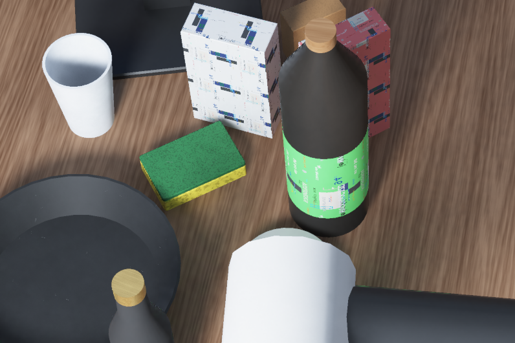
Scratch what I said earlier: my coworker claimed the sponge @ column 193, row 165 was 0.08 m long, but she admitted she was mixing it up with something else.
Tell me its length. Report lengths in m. It comes to about 0.1 m.
